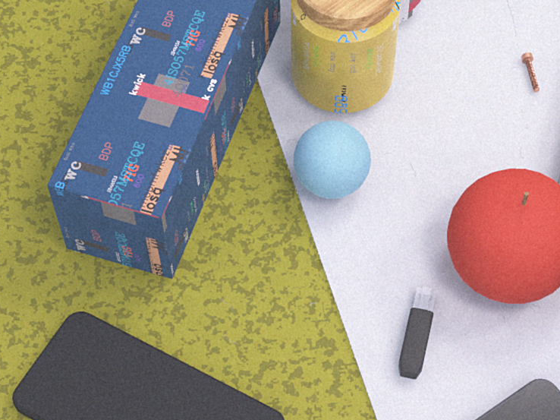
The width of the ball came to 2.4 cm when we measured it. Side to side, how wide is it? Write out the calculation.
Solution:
Actual size = 2.4 cm (your figure)
Answer: 2.4 cm
